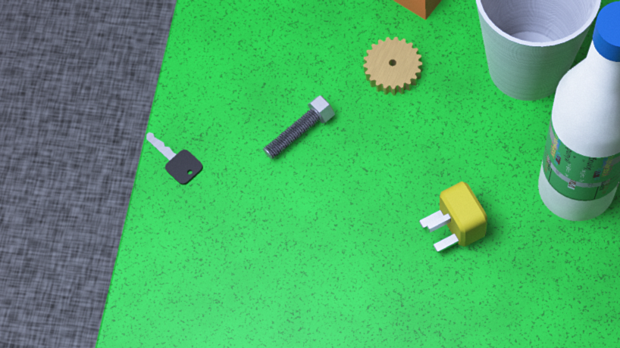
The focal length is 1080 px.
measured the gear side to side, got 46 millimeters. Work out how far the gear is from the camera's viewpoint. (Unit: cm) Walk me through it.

Physical size ~ 4.6 cm (as stated)
Opposite edges: (364, 66), (421, 66)
Size in the image = 421 - 364 = 57 px
Distance from the camera = focal length * physical size / size in the image = 1080 * 4.6 / 57 = 87.2 cm
